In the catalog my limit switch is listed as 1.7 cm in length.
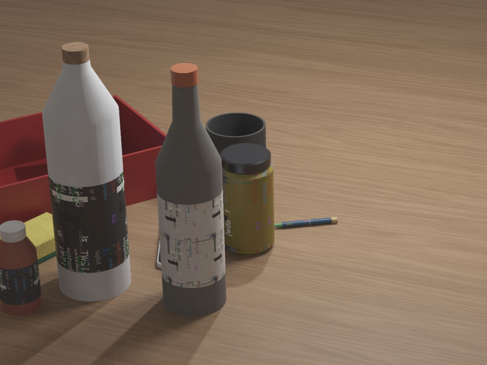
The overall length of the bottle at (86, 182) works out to 32 cm.
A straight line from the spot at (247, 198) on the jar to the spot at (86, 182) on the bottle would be 22 cm long.
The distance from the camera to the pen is 176 cm.
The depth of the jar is 165 cm.
